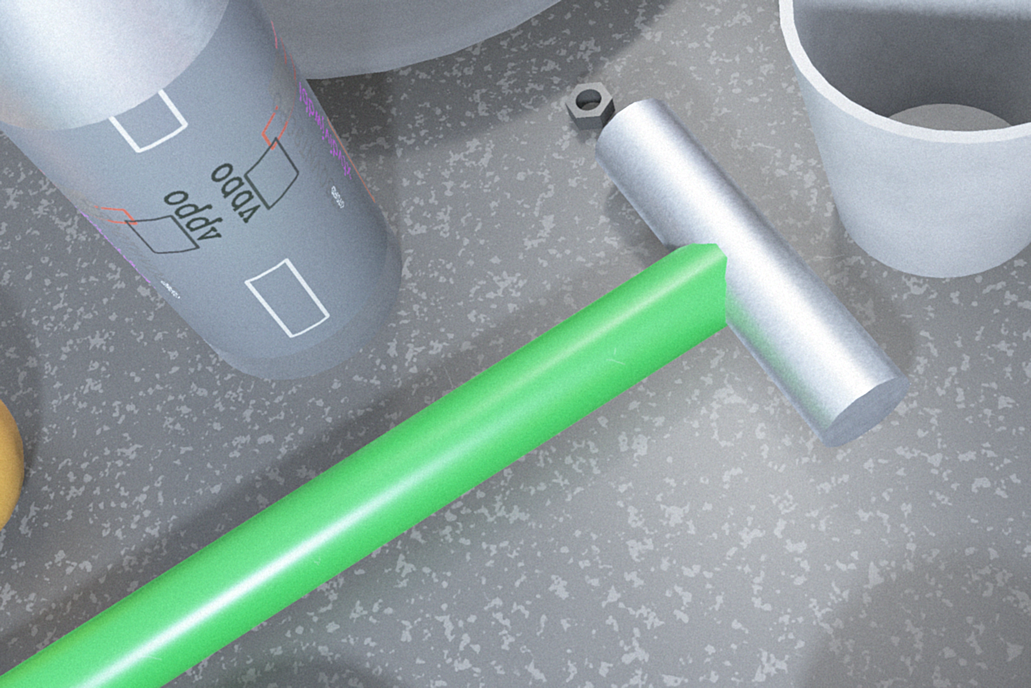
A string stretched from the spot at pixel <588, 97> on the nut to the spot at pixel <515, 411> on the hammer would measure 0.118 m.
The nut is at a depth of 0.398 m.
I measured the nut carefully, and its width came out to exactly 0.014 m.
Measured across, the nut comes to 0.014 m.
